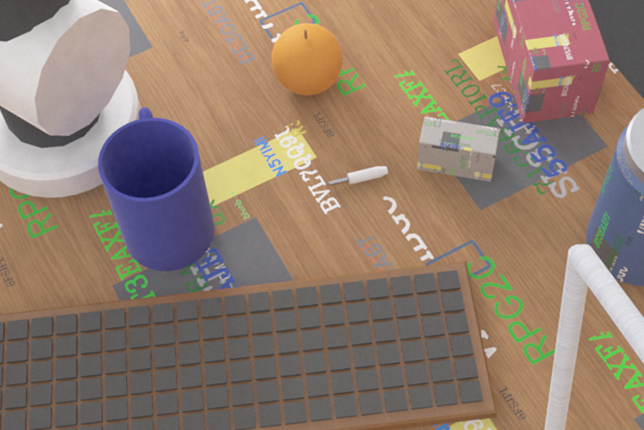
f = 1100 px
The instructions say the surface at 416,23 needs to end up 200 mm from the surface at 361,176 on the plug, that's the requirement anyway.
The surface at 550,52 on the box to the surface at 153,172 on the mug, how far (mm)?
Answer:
Approx. 345 mm.
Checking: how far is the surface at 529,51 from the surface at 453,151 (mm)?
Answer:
Approx. 105 mm.
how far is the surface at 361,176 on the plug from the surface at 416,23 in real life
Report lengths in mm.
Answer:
Approx. 184 mm.
